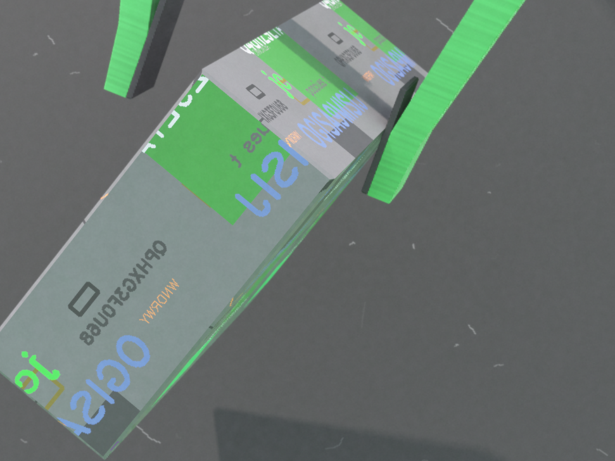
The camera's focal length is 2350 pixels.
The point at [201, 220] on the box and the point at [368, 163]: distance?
Approximately 229 millimeters.
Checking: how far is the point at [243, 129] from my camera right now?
Approximately 532 millimeters.
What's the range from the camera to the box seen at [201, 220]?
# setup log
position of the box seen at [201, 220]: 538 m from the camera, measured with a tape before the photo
About 538 millimeters, going by the photo. Is 538 m a typo?
